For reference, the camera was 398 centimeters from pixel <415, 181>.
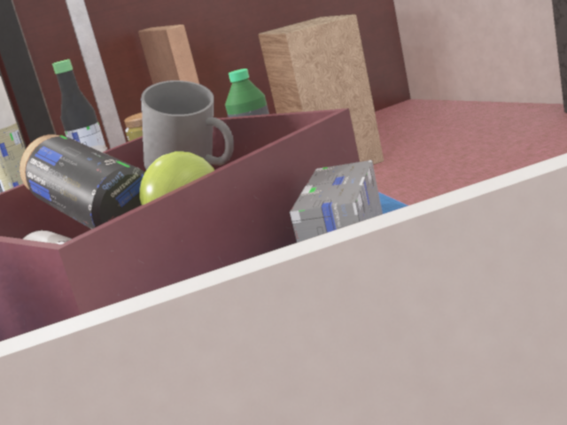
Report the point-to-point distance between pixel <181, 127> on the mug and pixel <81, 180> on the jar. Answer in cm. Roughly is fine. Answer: roughly 23 centimeters
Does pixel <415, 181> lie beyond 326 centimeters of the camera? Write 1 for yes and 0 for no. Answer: 1
